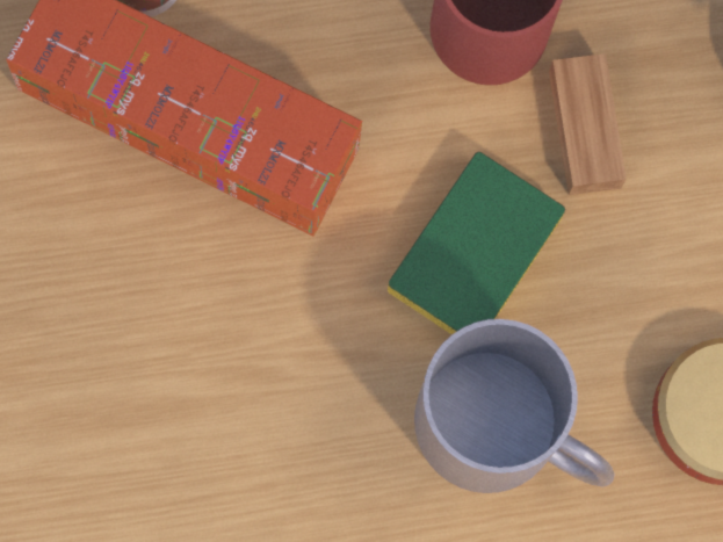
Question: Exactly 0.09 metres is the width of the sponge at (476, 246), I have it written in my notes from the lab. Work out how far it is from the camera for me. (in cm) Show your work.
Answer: Physical size = 9.0 cm, as given
Endpoints: (431, 219), (521, 279)
Apparent size = sqrt((521 - 431)^2 + (279 - 219)^2) = 108 px
Focal length ≈ 2640 px
Distance = focal length * physical size / apparent size = 2640 * 9.0 / 108 = 220.0 cm
